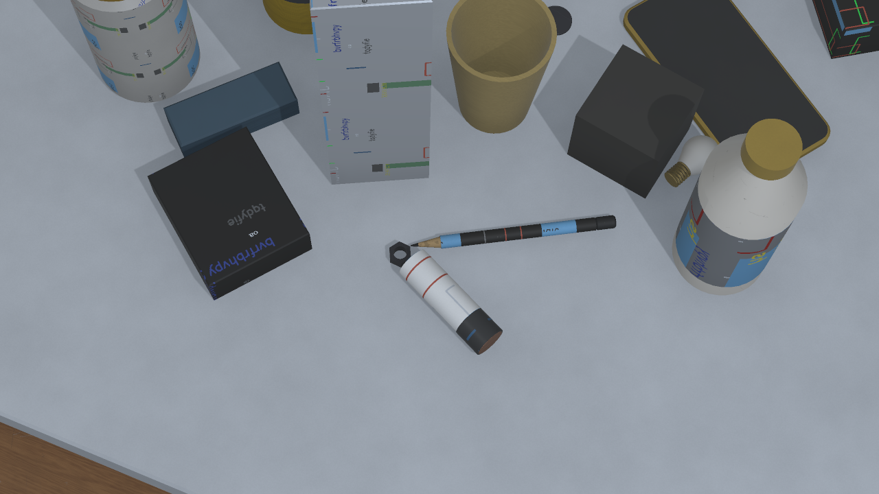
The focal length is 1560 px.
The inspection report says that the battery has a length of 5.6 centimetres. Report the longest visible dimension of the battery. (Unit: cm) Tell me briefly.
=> 5.6 cm.
